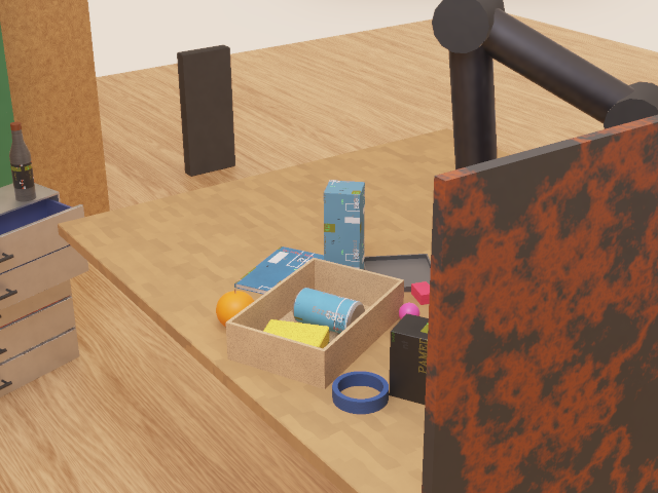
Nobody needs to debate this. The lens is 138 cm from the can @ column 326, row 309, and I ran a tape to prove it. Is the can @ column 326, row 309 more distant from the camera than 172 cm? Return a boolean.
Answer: false
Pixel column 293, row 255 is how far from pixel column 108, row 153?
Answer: about 224 cm
